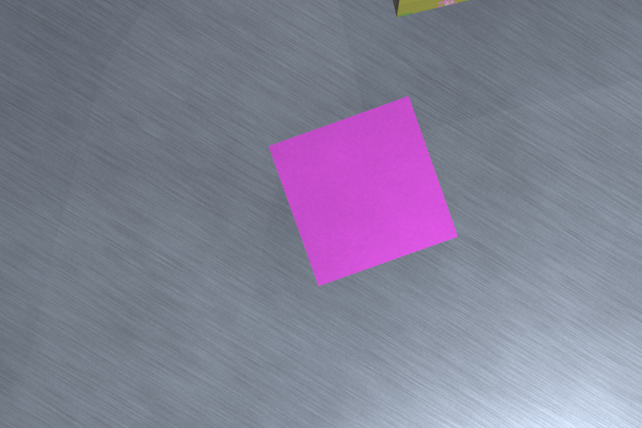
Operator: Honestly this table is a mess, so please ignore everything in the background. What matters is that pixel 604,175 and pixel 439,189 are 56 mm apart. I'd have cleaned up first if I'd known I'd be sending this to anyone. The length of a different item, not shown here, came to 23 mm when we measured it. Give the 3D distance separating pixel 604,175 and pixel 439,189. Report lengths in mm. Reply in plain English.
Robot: I get 56 mm.
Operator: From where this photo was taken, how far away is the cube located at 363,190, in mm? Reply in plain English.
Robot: The camera is 196 mm from the cube located at 363,190.
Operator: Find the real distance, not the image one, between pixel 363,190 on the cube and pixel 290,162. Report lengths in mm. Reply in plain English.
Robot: 17 mm
